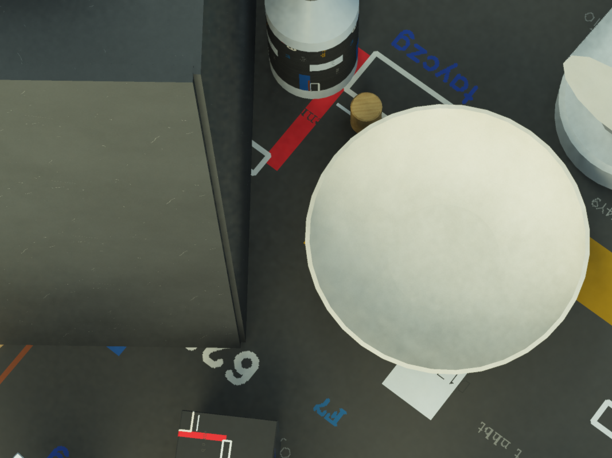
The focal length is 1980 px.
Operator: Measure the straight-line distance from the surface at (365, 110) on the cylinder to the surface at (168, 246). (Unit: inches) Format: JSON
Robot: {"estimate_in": 11.3}
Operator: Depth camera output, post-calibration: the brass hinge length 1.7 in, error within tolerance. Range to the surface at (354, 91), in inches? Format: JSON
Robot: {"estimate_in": 56.6}
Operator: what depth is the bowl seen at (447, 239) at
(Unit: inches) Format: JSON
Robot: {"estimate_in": 55}
